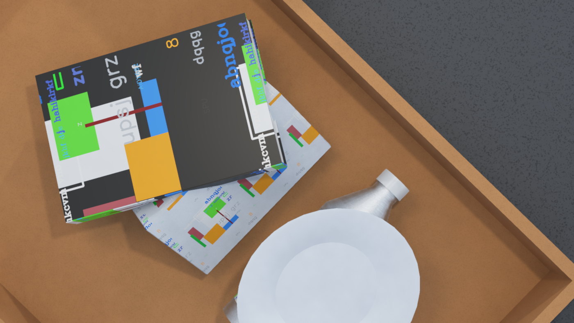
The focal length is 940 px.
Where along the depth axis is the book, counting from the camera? 0.826 metres
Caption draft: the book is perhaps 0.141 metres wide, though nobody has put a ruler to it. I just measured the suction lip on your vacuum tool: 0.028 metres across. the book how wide 0.138 metres
